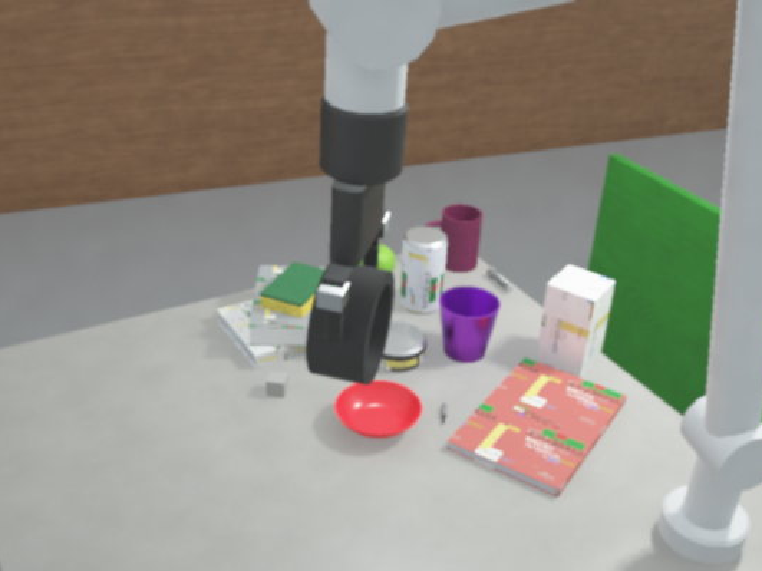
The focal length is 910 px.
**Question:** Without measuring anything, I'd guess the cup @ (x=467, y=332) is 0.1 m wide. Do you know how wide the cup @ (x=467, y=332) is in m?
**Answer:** Looks like 0.07 m.

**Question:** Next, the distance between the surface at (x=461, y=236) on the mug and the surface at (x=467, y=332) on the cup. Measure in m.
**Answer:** roughly 0.27 m

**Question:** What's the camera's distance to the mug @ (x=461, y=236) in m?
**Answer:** About 1.49 m.

